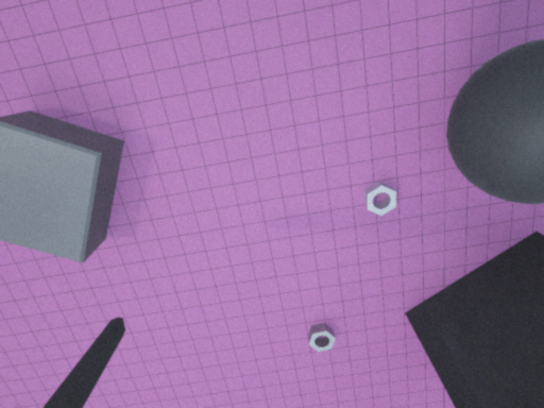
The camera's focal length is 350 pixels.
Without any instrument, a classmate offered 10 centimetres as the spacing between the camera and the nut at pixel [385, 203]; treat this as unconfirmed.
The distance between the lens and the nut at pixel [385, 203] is 16 centimetres.
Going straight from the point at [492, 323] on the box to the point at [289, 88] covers 13 centimetres.
